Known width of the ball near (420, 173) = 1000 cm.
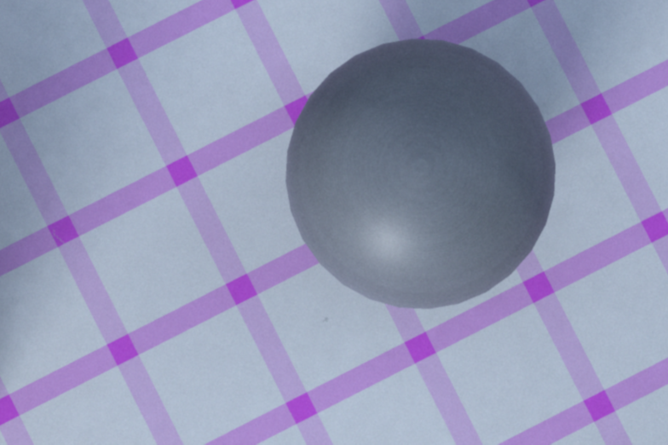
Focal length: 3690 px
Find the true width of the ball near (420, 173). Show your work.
1000 cm can't be right, so I'll go by the picture.
Distance from the camera ≈ 76.5 cm
Edges: (320, 84), (521, 263)
Size in the image = sqrt((521 - 320)^2 + (263 - 84)^2) = 269 px
Physical size = distance from the camera * size in the image / focal length = 76.5 * 269 / 3690 = 5.6 cm
